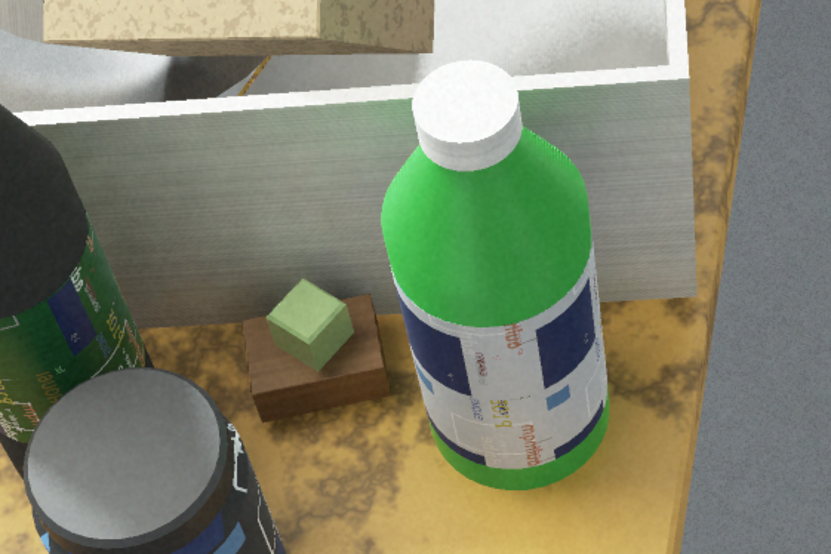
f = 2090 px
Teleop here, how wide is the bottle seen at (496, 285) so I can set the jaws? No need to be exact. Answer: 6 cm.
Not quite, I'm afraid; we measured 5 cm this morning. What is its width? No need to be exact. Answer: 5 cm.
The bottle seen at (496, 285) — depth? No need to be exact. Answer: 50 cm.
